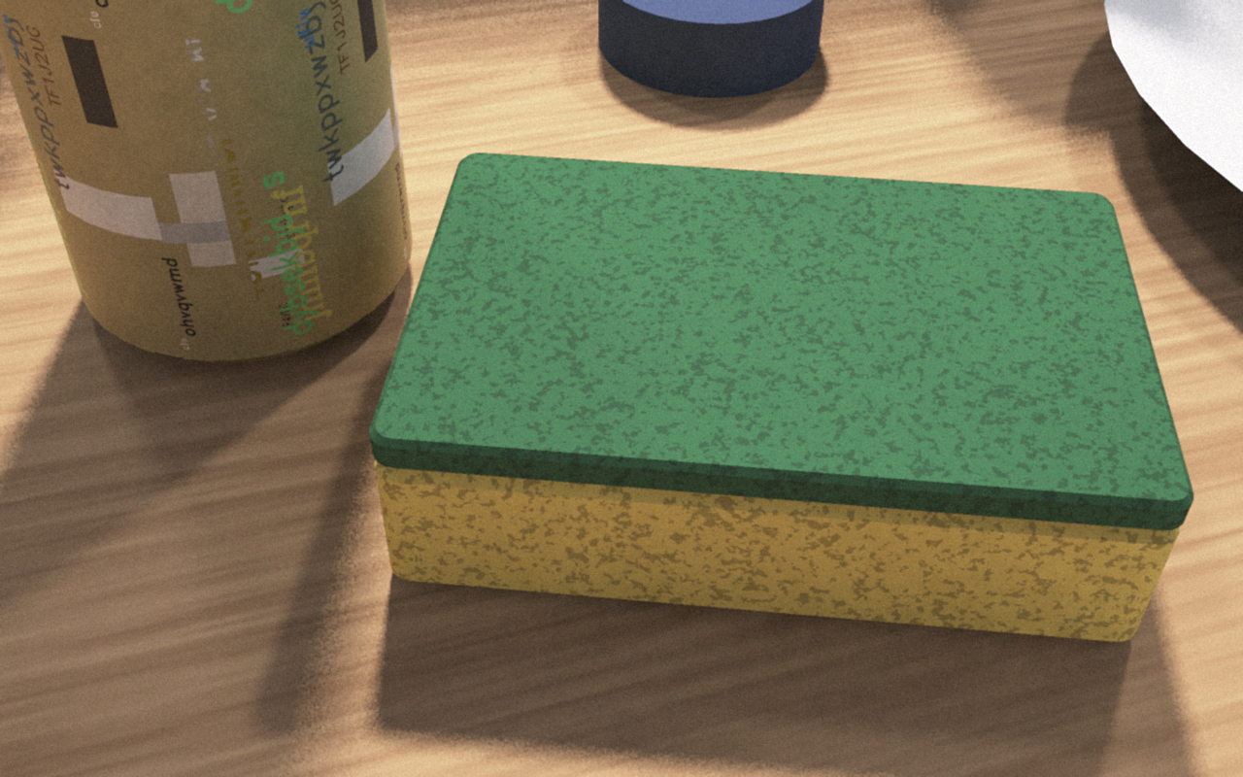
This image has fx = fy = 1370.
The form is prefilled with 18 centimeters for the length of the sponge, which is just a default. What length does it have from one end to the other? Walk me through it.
Distance from the camera ≈ 19.9 cm
Endpoints: (394, 355), (1173, 423)
Size in the image = √((1173 - 394)² + (423 - 355)²) = 782 px
Actual size = distance from the camera × size in the image / focal length = 19.9 × 782 / 1370 = 11.4 cm
